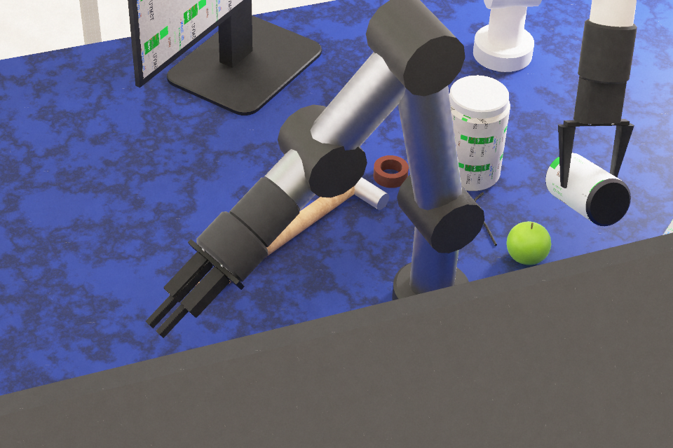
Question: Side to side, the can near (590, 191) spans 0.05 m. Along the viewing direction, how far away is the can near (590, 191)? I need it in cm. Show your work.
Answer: Real size = 5.0 cm (as stated)
Edge pixels: (574, 209), (601, 169)
Size in the image = sqrt((601 - 574)**2 + (209 - 169)**2) = 48 px
Focal length ~ 1360 px
Distance = focal length * real size / size in the image = 1360 * 5.0 / 48 = 141.7 cm
